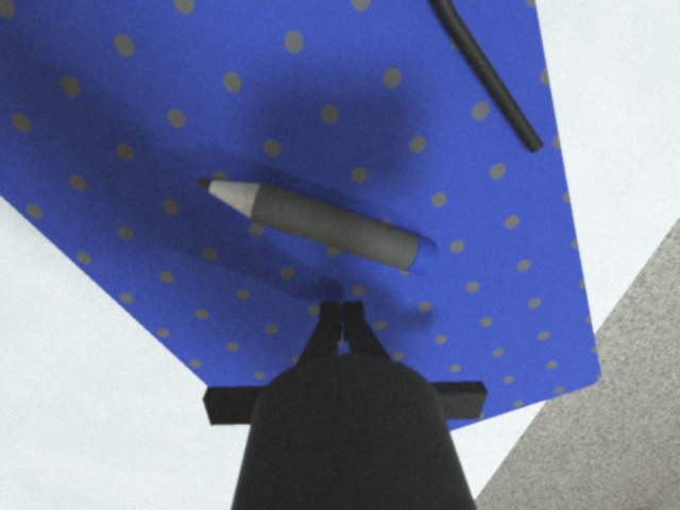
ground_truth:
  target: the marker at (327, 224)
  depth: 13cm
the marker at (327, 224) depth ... 13cm
